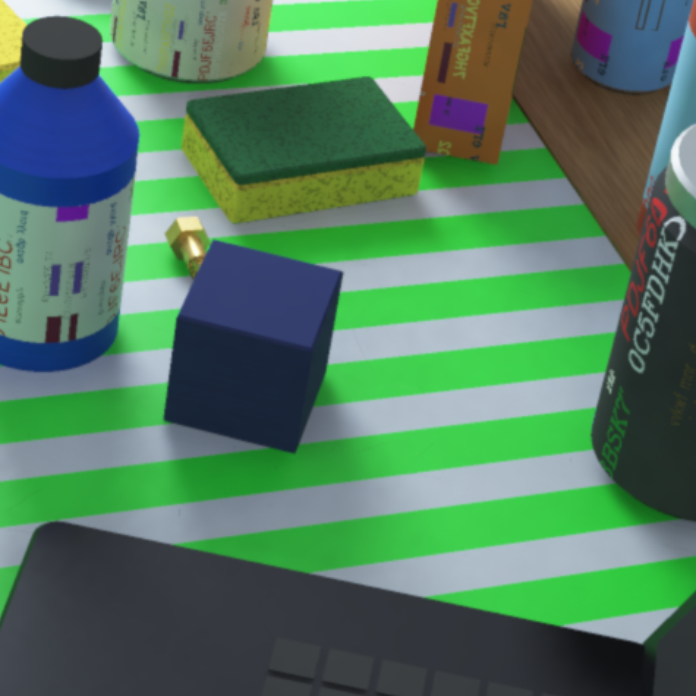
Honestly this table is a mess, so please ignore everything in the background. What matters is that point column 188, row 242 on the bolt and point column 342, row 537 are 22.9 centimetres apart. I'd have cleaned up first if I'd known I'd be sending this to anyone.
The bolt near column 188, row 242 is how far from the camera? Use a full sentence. The camera is separated from the bolt near column 188, row 242 by 144.8 centimetres.
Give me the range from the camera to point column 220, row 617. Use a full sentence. In camera coordinates, point column 220, row 617 has a depth of 122.4 centimetres.
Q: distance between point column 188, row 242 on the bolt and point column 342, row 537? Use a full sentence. The straight-line distance between point column 188, row 242 on the bolt and point column 342, row 537 is 22.9 centimetres.
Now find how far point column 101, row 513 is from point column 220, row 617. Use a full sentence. The 3D distance between point column 220, row 617 and point column 101, row 513 comes to 10.2 centimetres.
